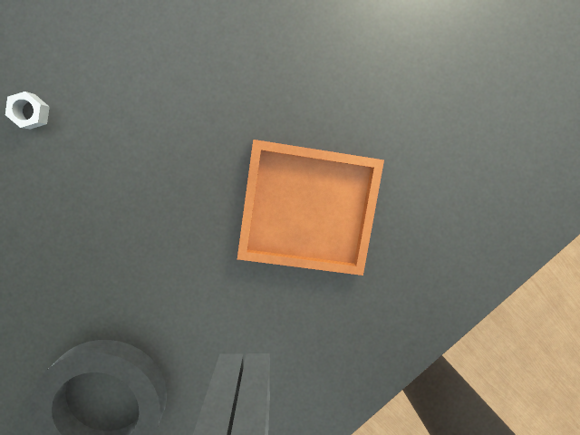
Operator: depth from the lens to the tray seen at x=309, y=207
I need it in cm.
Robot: About 34.4 cm from the camera.
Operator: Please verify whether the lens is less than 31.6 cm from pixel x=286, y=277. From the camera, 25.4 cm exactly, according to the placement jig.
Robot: Yes
